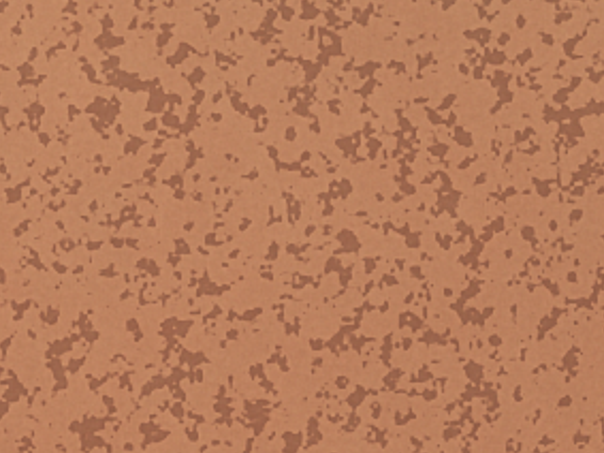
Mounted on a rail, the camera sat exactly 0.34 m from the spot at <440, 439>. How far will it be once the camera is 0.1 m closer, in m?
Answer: Going by the figure you gave, it's 0.24 m.
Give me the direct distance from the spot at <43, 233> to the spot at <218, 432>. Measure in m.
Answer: I get 0.03 m.
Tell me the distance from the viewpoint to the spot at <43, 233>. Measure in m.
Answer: That's 0.334 m.
